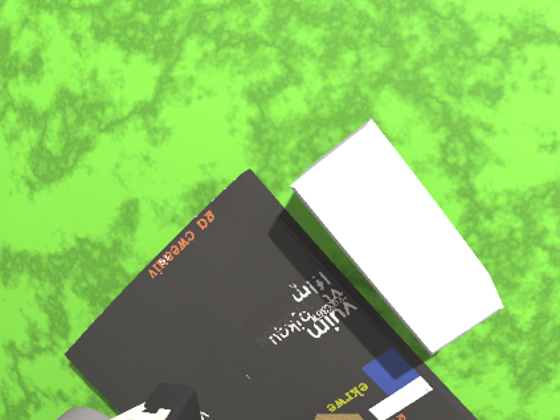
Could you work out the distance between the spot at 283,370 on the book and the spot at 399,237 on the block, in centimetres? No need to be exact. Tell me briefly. Just about 8 centimeters.
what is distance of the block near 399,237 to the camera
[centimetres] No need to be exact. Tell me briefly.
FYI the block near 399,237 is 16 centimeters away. 16 centimeters from the camera.
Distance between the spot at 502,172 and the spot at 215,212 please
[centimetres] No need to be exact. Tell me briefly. Straight line: 11 centimeters.
